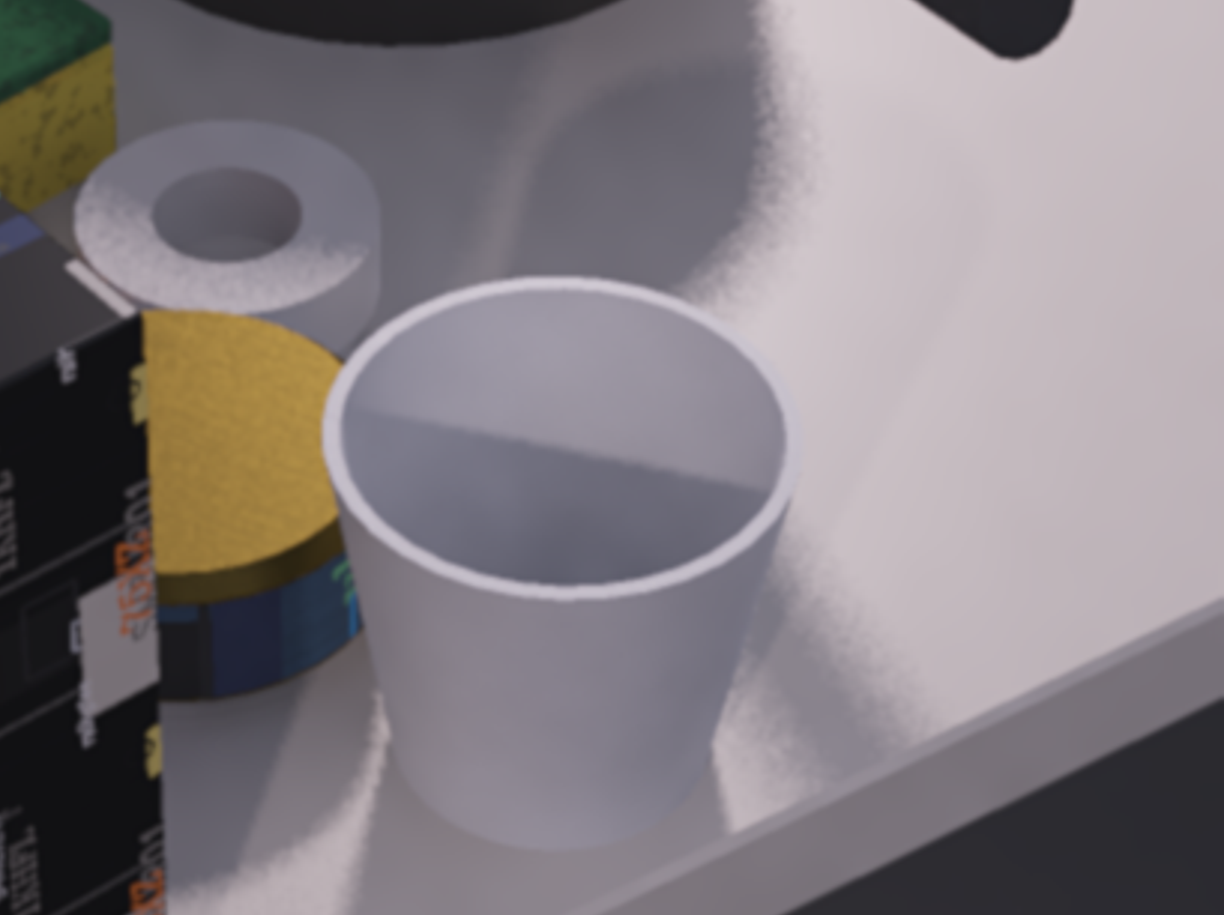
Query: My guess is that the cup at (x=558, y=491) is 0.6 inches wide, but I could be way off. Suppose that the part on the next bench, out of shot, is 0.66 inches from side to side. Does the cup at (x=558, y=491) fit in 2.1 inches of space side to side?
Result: nope
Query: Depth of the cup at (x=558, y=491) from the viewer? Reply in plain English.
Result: It's 35.8 inches away.
